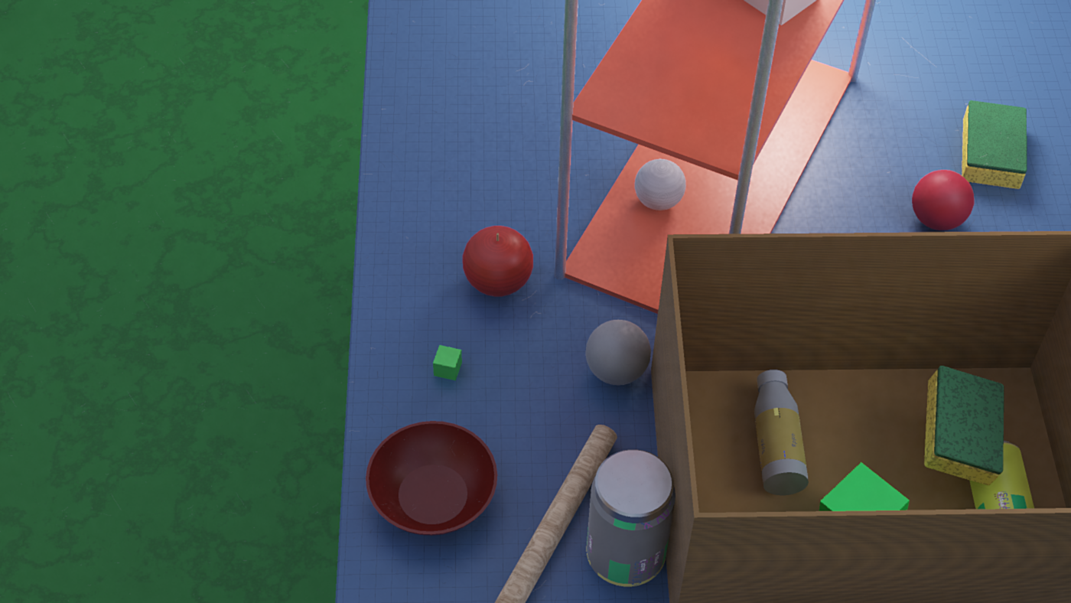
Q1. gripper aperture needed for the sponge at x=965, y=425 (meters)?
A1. Something like 0.07m.

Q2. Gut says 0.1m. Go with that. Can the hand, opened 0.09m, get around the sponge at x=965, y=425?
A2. yes

